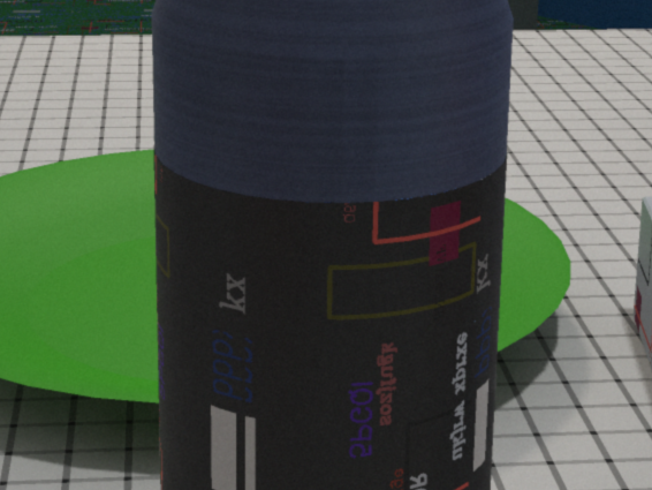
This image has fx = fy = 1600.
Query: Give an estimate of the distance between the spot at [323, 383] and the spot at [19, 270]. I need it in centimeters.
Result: About 27 centimetres, straight-line.
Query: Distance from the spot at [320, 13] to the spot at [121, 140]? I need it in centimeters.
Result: ~43.4 centimetres
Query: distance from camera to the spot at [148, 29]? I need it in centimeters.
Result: The spot at [148, 29] sits about 391 centimetres away.
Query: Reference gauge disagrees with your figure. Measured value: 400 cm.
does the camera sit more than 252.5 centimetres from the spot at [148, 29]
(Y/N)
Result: Y
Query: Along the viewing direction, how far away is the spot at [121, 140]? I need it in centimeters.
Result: 67.7 centimetres from the camera.
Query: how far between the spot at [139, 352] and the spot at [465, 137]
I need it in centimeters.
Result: It comes to 23.1 centimetres.
